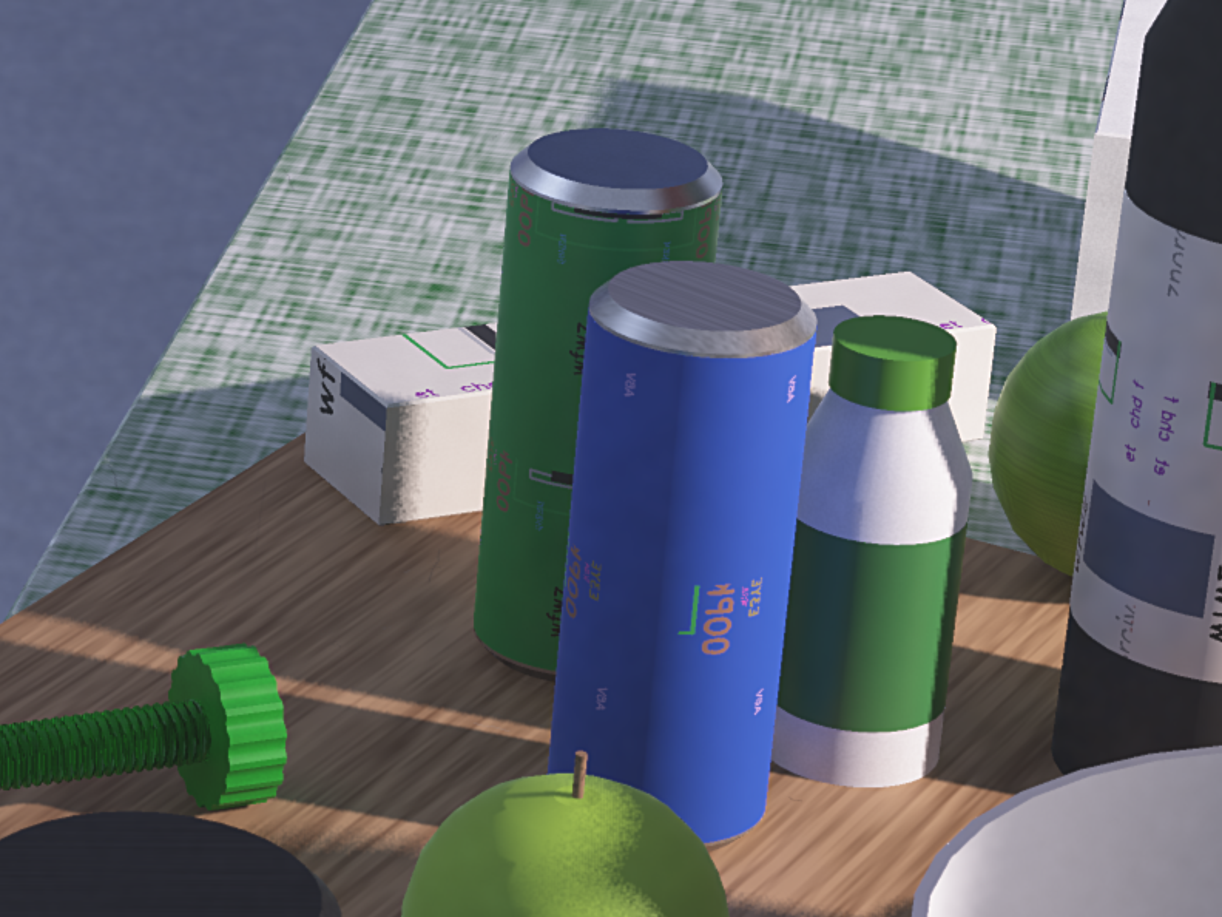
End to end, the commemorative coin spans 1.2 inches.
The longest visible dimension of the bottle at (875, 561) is 4.6 inches.
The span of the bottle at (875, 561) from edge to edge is 1.6 inches.
